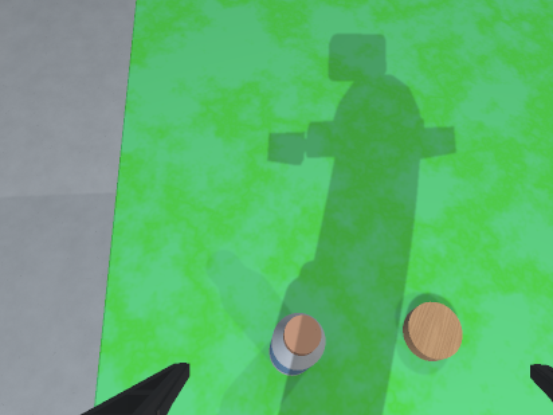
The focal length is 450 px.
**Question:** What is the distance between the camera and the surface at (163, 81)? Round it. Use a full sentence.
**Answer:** The depth of the surface at (163, 81) is 60 cm.

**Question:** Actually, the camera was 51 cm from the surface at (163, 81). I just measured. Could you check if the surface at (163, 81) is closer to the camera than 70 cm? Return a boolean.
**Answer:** True

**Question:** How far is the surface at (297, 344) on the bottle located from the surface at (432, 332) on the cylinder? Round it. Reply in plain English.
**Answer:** Straight-line distance, the surface at (297, 344) on the bottle to the surface at (432, 332) on the cylinder: 15 cm.

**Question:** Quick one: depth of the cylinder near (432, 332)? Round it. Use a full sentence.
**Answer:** The camera is separated from the cylinder near (432, 332) by 39 cm.

